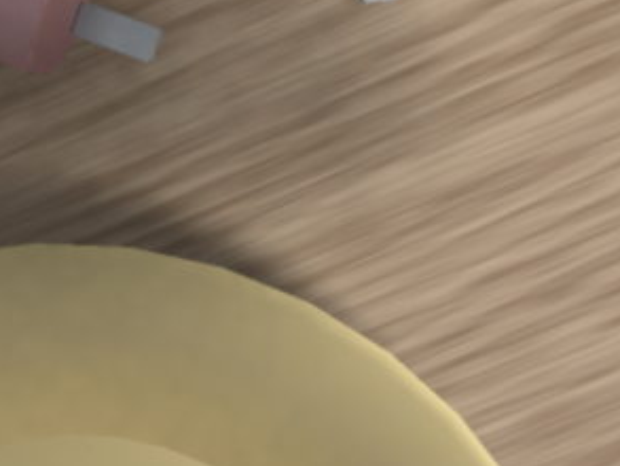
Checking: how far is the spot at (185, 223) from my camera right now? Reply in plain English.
The camera sees the spot at (185, 223) at a depth of 17.1 centimetres.
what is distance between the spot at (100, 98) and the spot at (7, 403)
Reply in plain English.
In the real scene, the spot at (100, 98) and the spot at (7, 403) are separated by 6 centimetres, point to point.
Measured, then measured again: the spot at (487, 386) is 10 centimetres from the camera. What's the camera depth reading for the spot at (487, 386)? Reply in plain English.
The camera sees the spot at (487, 386) at a depth of 10 centimetres.
